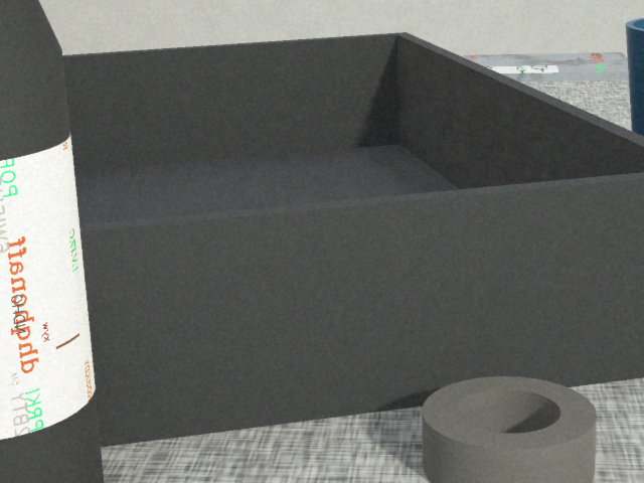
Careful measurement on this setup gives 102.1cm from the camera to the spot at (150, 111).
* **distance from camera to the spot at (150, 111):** 102.1cm
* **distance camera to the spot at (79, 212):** 90cm
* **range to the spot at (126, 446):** 54.4cm
